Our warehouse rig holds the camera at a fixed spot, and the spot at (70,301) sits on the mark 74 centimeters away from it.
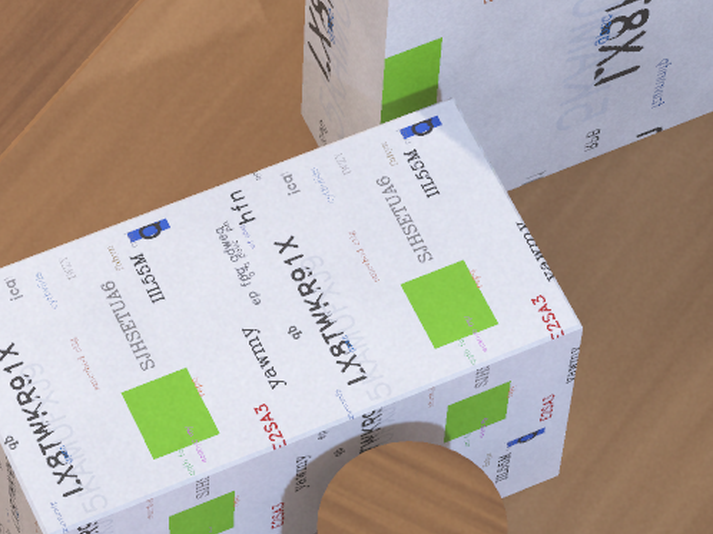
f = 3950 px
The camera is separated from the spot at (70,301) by 74 centimeters.
